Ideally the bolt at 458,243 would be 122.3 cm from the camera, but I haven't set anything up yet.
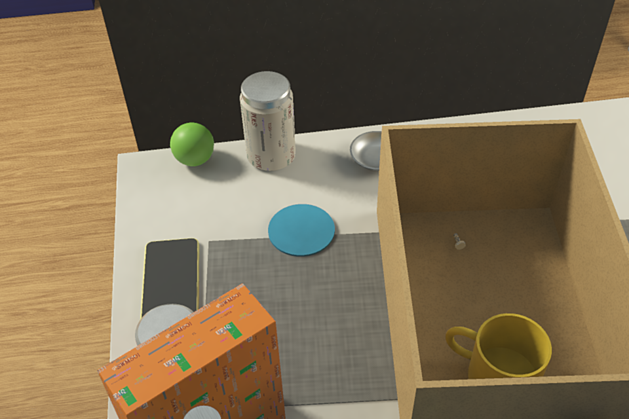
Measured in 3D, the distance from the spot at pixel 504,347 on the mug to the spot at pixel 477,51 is 69.8 cm.
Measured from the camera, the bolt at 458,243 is 107.3 cm away.
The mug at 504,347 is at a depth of 97.1 cm.
